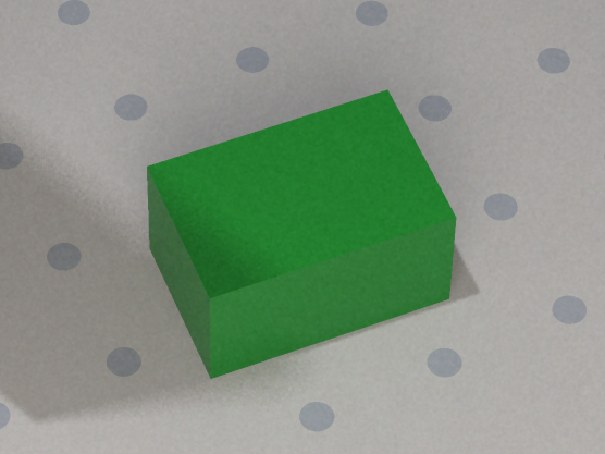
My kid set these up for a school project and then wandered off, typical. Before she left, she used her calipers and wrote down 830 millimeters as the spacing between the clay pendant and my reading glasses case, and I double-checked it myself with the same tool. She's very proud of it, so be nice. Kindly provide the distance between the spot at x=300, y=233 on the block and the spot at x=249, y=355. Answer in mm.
Straight line: 39 millimeters.

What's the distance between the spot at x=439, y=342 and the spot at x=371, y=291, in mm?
My estimate is 25 millimeters.

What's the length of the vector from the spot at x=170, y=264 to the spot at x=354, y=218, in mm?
Straight line: 53 millimeters.

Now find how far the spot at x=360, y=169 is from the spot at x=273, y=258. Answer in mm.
The distance is about 37 millimeters.

